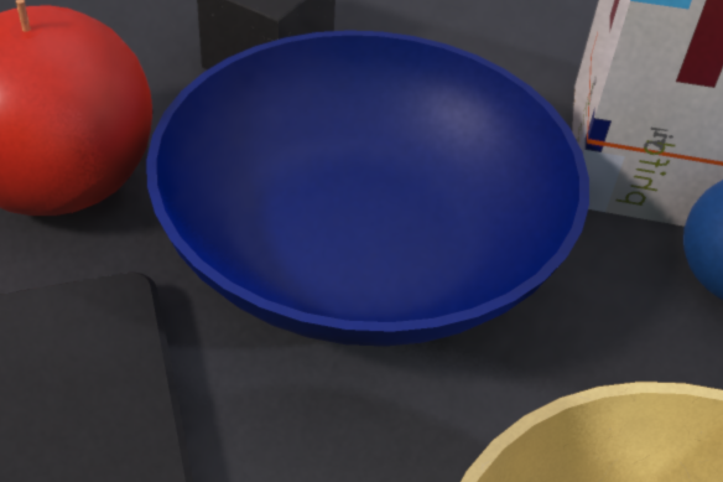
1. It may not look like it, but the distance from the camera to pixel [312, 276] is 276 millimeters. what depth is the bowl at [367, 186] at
304 millimeters from the camera.
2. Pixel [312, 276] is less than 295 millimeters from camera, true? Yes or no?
yes
